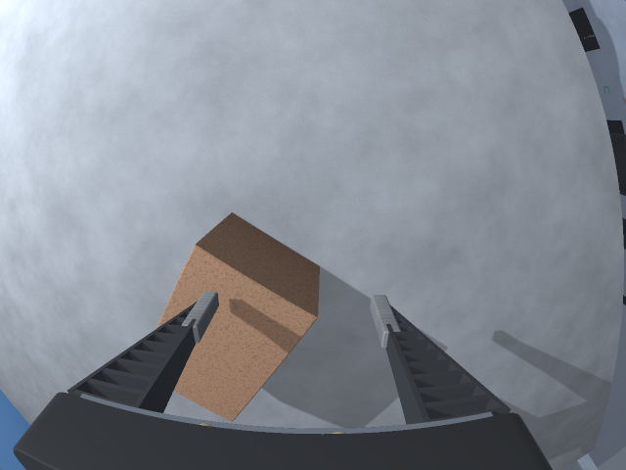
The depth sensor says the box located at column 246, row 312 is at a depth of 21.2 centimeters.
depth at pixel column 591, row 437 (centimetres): 40.7
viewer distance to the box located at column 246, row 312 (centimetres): 21.2
